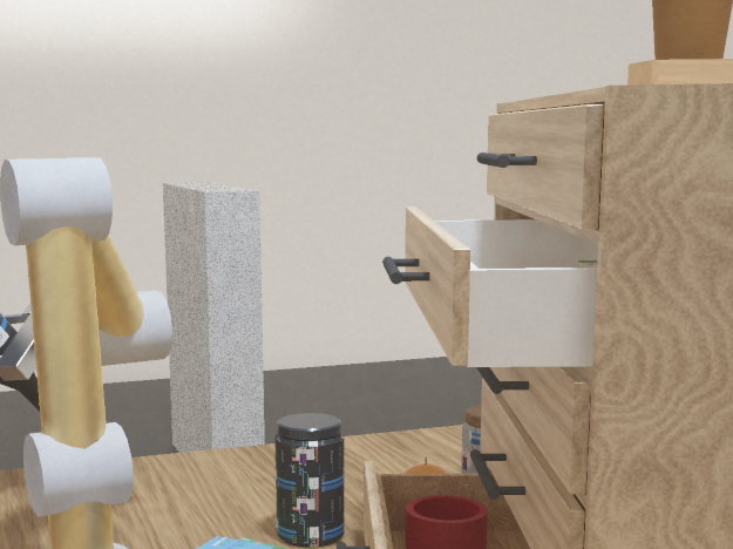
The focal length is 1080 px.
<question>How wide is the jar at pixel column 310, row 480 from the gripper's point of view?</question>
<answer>Roughly 3.1 inches</answer>
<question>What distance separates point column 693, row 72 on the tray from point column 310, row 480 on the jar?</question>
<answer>Roughly 24.4 inches</answer>
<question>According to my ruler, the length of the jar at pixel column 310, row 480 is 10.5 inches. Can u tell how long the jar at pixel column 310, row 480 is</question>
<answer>10.5 inches</answer>
